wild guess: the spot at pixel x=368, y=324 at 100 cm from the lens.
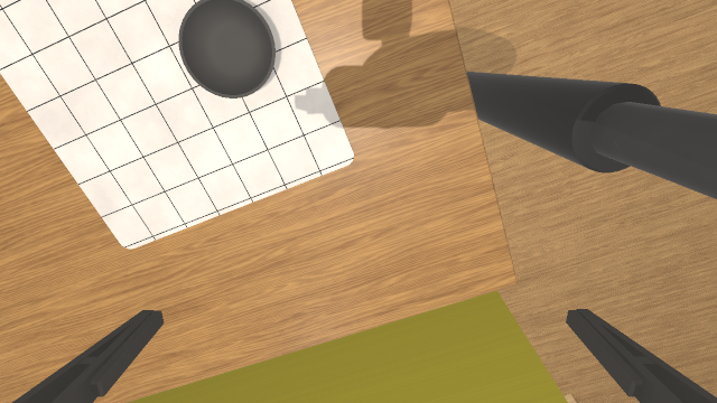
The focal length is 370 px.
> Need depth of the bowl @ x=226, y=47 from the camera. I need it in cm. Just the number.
35.1
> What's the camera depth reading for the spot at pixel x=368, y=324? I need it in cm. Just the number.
47.5
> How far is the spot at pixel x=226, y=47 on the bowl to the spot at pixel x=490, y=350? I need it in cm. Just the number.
54.3
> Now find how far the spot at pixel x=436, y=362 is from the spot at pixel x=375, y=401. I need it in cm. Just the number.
11.1
